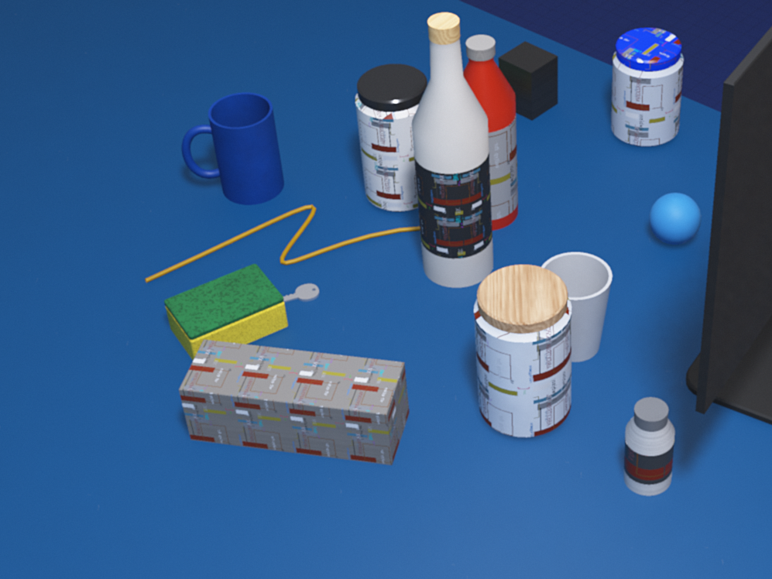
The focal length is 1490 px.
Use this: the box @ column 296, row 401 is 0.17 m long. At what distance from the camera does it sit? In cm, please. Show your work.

Physical span ≈ 17.0 cm (given)
Edge pixels: (181, 386), (408, 415)
Apparent span = √((408 - 181)² + (415 - 386)²) = 229 px
Depth = focal length · physical span / apparent span = 1490 · 17.0 / 229 = 110.6 cm
